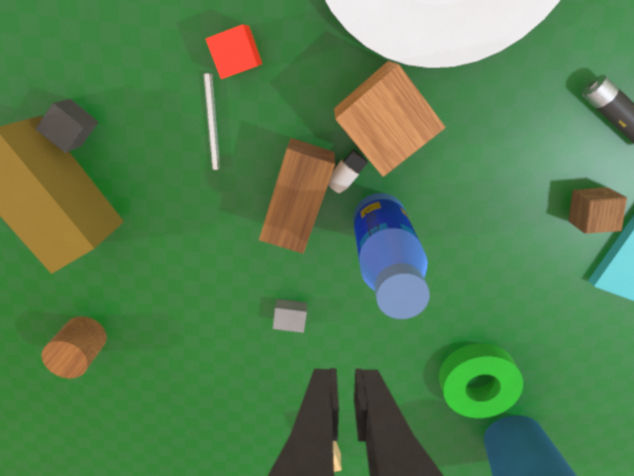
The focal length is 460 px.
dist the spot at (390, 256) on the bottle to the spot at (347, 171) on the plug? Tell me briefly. approx 95mm
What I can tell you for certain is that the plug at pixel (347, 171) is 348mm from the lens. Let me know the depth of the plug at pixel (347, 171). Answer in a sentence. That's given as 348mm.
